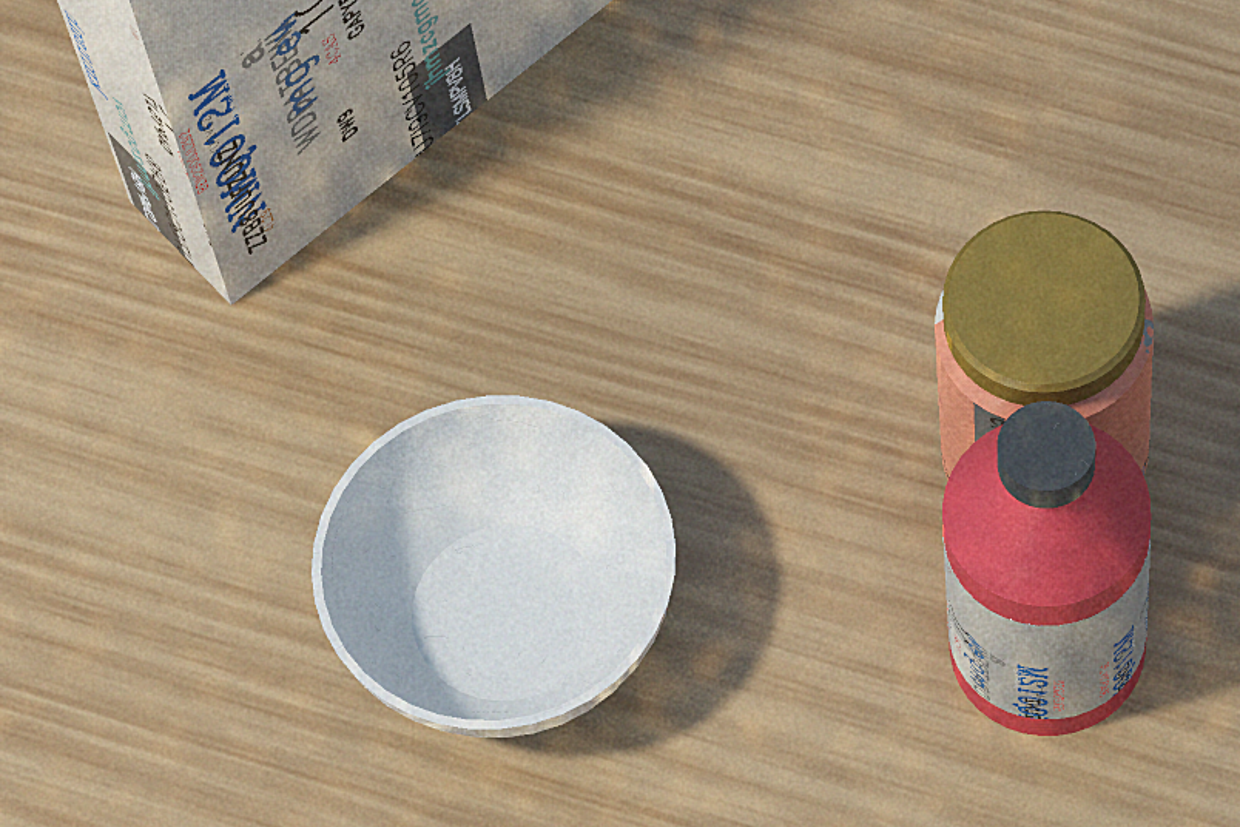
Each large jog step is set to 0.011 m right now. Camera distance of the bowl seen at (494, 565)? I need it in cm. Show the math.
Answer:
Real span ≈ 11.7 cm
Edges: (312, 567), (673, 567)
Span in the image = 673 - 312 = 361 px
Focal length ≈ 5060 px
Distance from the camera = focal length · real span / span in the image = 5060 · 11.7 / 361 = 164.0 cm
